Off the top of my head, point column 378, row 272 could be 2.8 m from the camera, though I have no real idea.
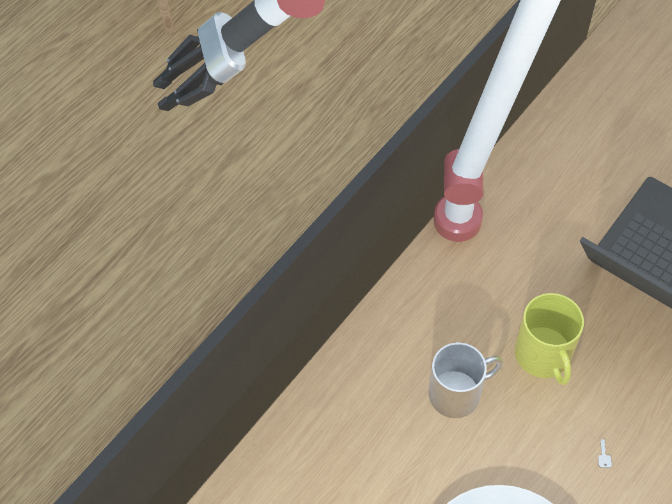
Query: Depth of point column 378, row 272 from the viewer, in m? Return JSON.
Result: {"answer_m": 2.07}
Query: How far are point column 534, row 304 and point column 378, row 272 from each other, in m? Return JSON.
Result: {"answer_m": 0.45}
